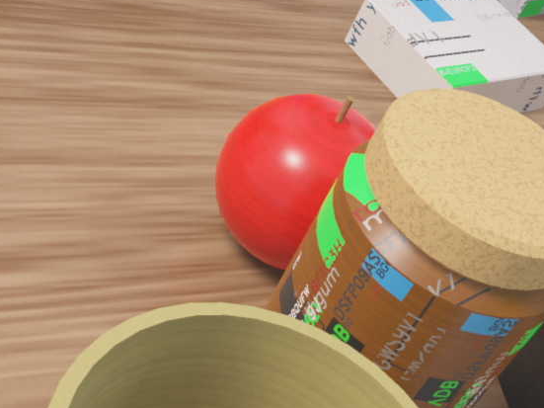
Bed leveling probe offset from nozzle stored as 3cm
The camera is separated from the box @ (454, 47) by 50cm.
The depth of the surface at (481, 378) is 27cm.
